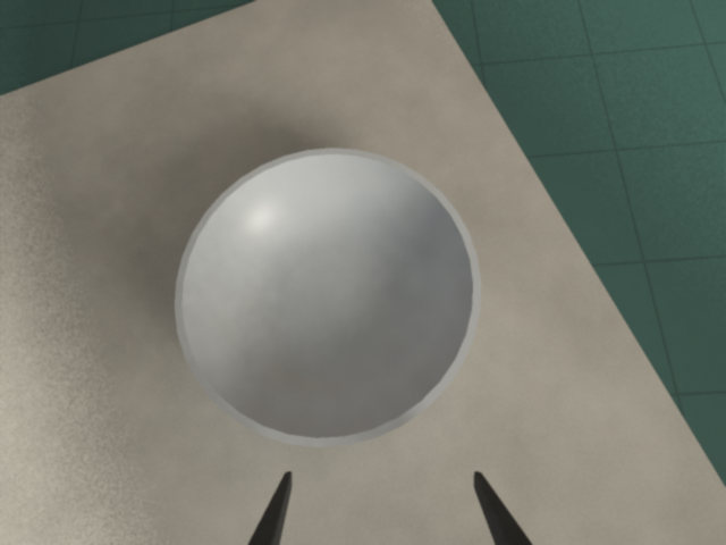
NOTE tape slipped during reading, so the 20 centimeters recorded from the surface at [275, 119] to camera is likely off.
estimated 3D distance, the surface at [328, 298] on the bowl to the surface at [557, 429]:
10.7 centimeters
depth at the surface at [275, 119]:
22.9 centimeters
